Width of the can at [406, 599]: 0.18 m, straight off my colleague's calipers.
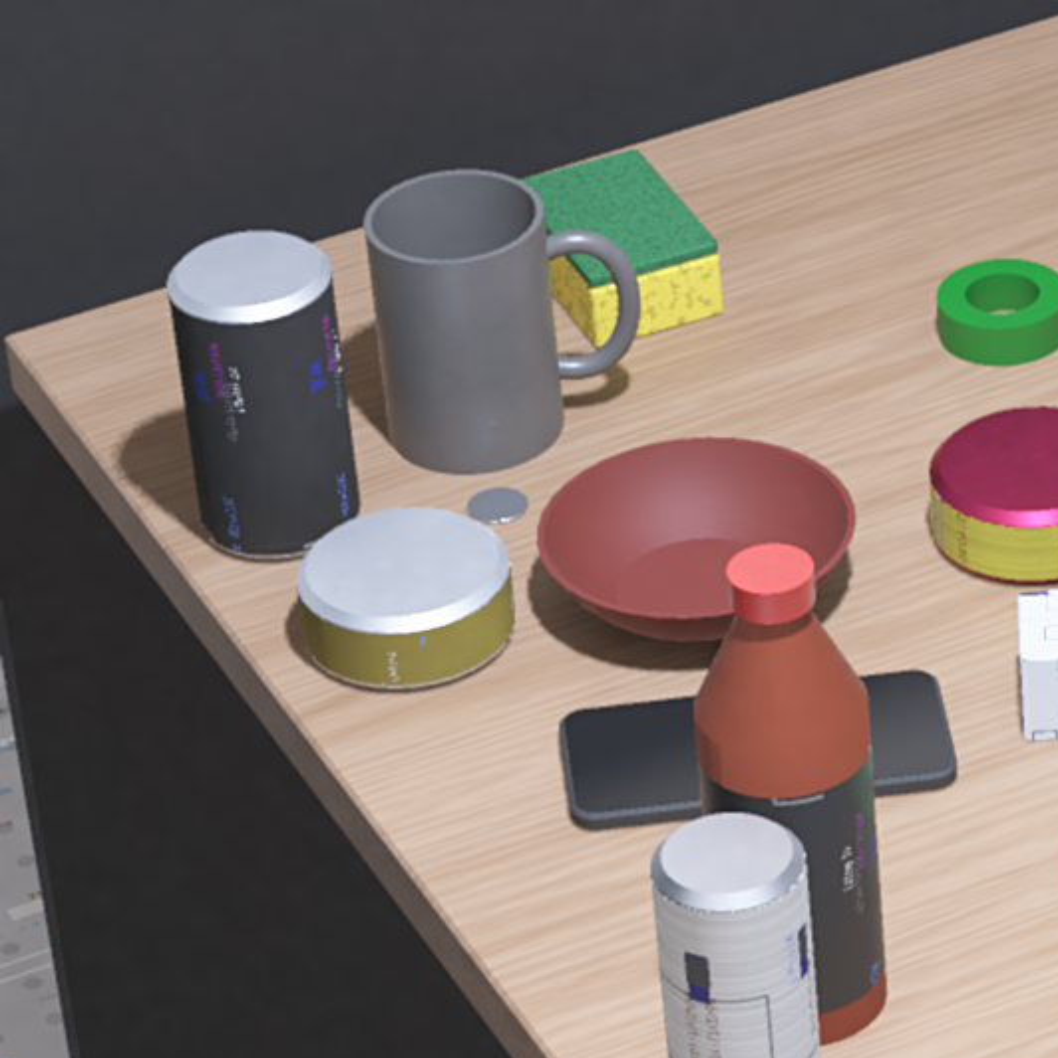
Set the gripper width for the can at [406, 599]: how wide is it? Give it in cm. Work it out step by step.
Real size ≈ 18.0 cm (given)
Answer: 18.0 cm
